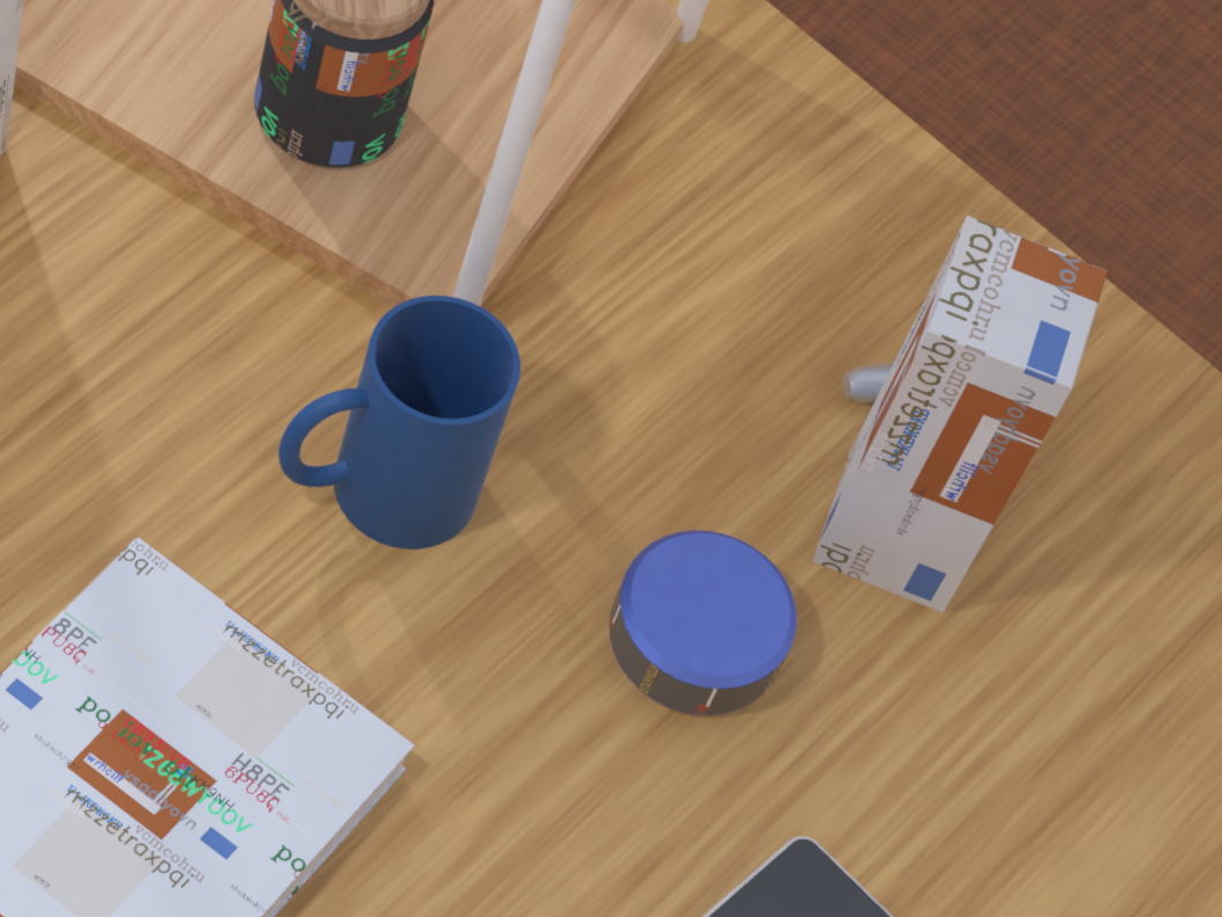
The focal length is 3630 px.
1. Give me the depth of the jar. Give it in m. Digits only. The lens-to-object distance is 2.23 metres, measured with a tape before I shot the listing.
2.23
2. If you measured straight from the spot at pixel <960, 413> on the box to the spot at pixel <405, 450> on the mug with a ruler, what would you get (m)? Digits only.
0.33
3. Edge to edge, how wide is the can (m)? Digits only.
0.11
